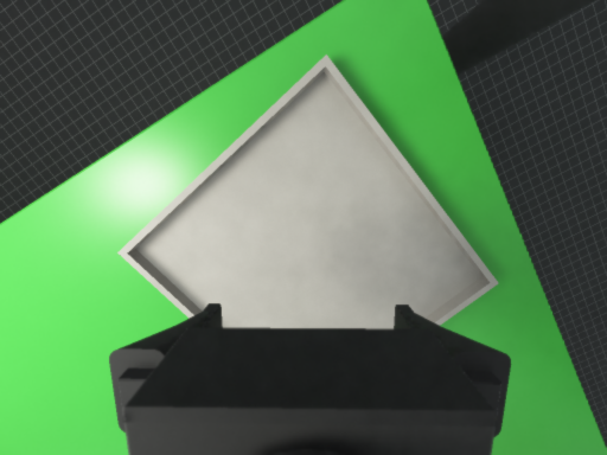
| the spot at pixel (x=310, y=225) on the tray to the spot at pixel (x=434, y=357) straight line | 18cm. |
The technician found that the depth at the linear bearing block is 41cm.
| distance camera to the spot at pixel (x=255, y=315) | 26cm. |
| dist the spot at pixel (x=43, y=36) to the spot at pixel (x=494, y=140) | 134cm. |
